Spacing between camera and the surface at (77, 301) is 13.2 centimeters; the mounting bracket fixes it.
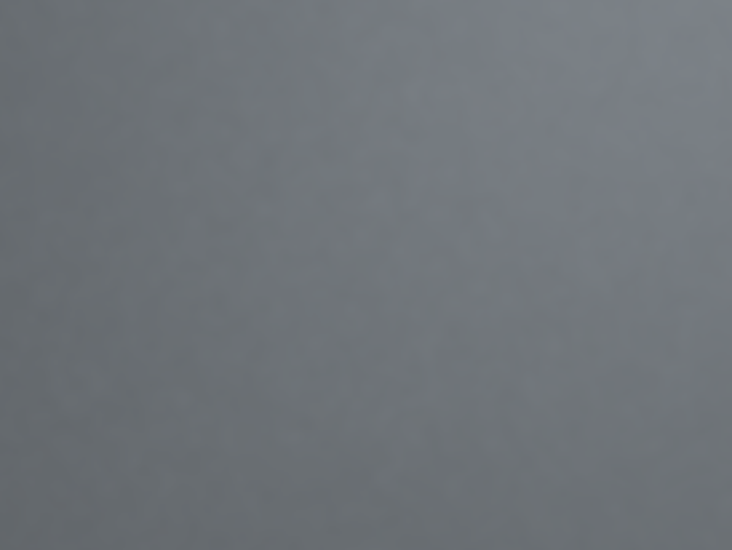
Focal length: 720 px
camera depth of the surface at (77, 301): 13.2 centimeters
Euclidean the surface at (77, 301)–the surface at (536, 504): 9 centimeters
